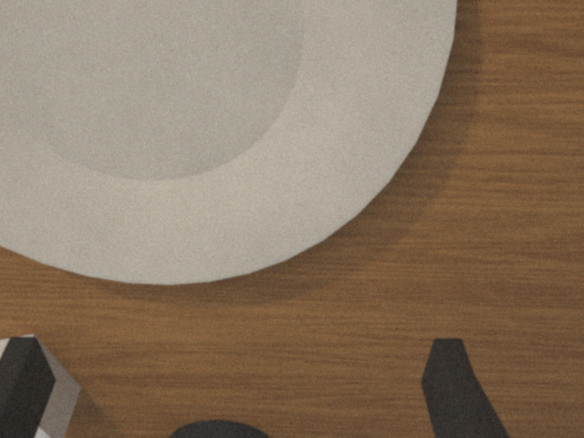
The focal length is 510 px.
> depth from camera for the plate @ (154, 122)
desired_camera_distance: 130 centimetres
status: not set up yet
22.5 centimetres
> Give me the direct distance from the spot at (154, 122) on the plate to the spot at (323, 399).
24.5 centimetres
